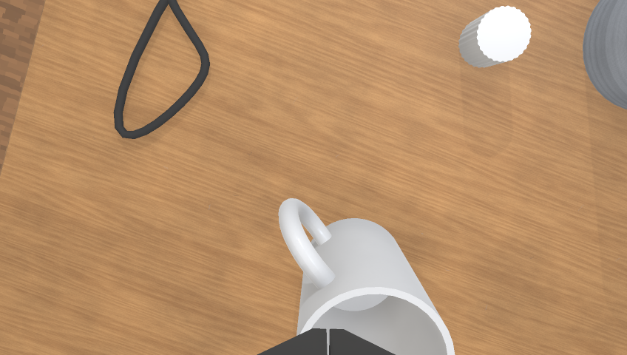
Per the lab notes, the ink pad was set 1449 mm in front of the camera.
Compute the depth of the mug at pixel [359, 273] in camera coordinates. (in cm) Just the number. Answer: 18.6
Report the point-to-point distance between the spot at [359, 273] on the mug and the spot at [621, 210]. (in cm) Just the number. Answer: 20.3
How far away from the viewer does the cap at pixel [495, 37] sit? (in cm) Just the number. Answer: 23.3
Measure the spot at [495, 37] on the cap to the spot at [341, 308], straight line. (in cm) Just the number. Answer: 19.1
